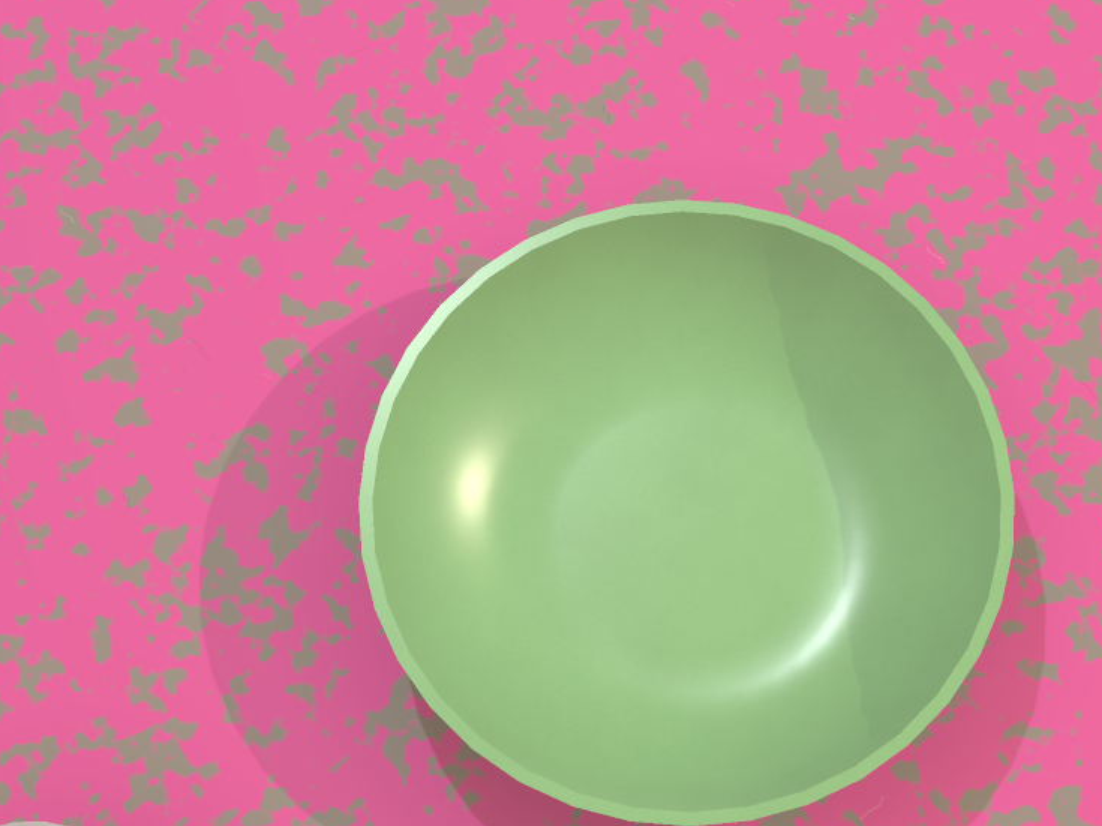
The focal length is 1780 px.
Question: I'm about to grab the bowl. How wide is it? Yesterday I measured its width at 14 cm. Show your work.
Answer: Physical size = 14.0 cm (your figure)
No estimate is needed, so the answer is 14.0 cm.
